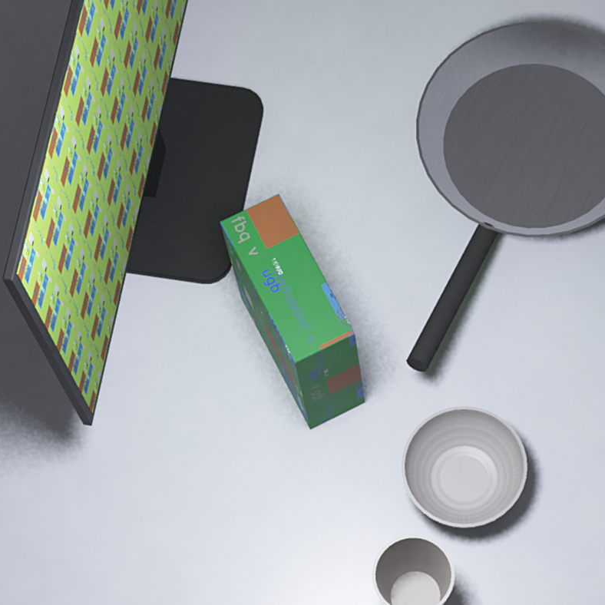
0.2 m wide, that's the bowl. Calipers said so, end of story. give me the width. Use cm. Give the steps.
Physical size = 20.0 cm, as given
No estimate is needed, so the answer is 20.0 cm.
